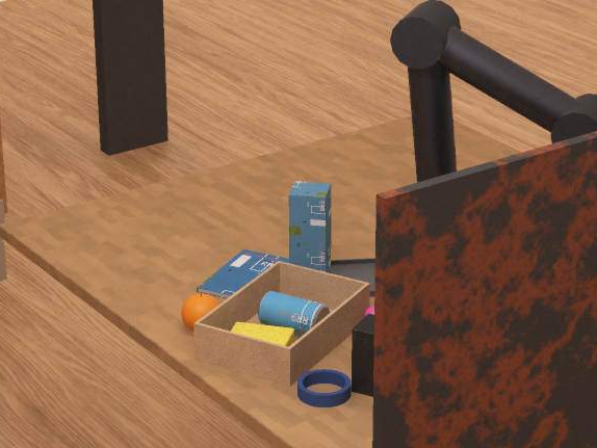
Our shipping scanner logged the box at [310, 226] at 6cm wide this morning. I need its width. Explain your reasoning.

Actual size ≈ 6.0 cm (as stated)
There's nothing to calculate: the width is 6.0 cm.
